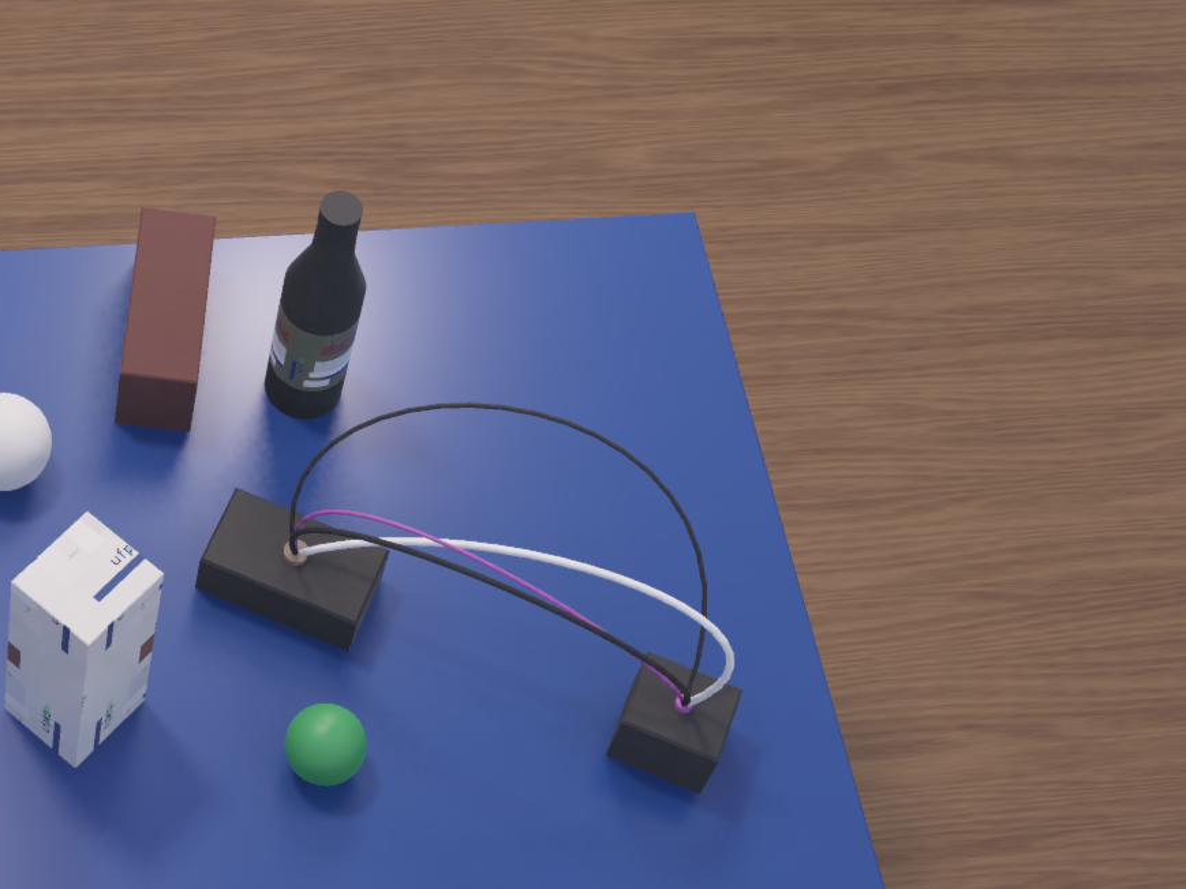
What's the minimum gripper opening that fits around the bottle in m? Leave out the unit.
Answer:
0.06
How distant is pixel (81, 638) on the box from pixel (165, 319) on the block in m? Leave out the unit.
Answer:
0.35
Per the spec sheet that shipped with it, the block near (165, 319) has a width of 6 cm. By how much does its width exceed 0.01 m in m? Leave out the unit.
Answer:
0.05
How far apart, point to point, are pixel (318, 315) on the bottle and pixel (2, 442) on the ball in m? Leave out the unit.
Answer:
0.26
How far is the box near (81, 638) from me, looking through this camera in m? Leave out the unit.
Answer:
1.81
